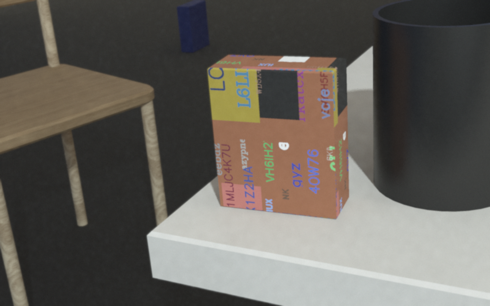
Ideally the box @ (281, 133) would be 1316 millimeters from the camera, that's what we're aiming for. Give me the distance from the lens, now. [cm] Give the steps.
Physical size: about 7.1 cm
Edges: (214, 138), (347, 135)
Apparent size = sqrt((347 - 214)^2 + (138 - 135)^2) = 133 px
Focal length: about 710 px
Distance = focal length * physical size / apparent size = 710 * 7.1 / 133 = 37.9 cm
